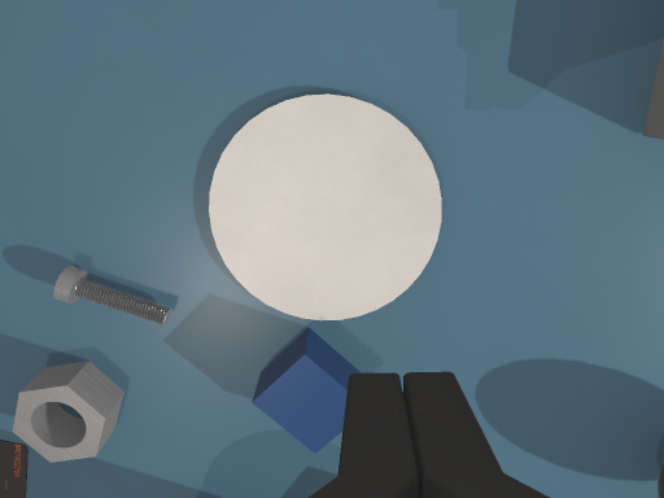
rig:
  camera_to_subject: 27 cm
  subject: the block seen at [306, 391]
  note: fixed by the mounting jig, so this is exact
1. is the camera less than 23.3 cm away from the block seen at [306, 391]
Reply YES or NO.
NO
